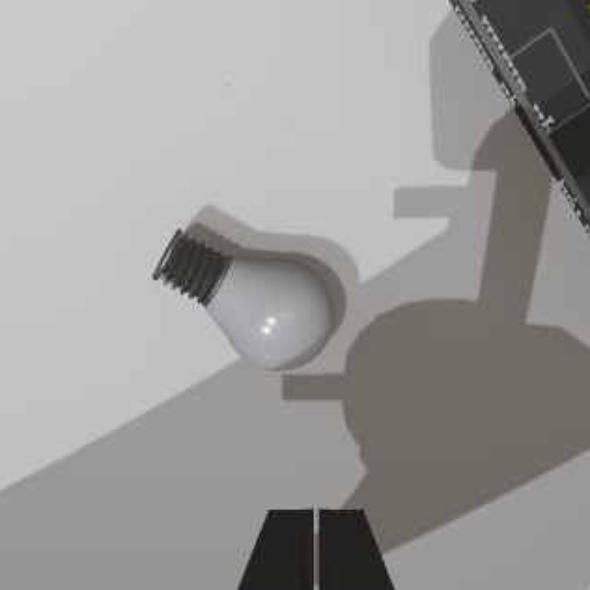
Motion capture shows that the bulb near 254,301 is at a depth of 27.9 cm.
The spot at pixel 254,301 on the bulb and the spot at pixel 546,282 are 12.4 cm apart.
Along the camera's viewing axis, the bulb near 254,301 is 27.9 cm out.
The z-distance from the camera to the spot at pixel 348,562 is 15.5 cm.
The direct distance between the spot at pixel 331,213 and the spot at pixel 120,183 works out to 8.2 cm.
